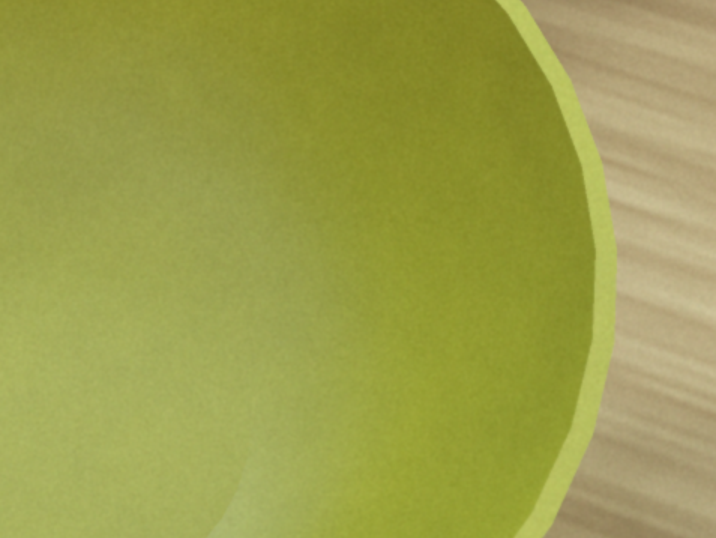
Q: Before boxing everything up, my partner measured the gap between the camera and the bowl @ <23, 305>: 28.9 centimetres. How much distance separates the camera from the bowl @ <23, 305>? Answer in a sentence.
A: It's 28.9 centimetres, as stated.
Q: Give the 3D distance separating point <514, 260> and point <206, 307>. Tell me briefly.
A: Straight line: 4.9 centimetres.
